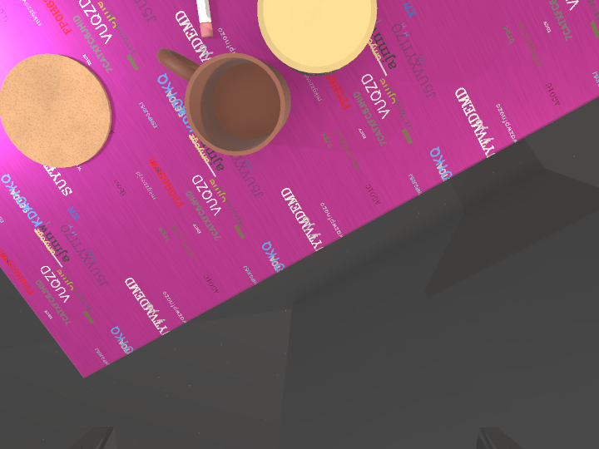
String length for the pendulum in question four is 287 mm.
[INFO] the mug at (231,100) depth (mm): 445
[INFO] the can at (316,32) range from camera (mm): 329
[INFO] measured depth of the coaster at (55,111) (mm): 451
